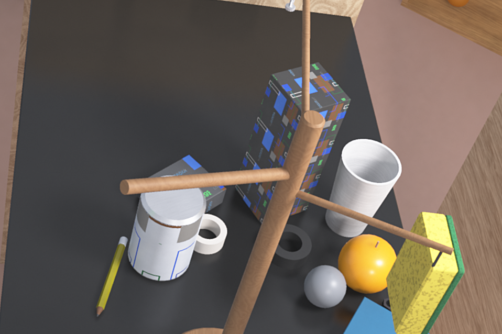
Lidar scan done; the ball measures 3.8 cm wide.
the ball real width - 3.8 cm.
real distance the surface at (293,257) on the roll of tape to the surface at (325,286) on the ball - 5.4 cm.
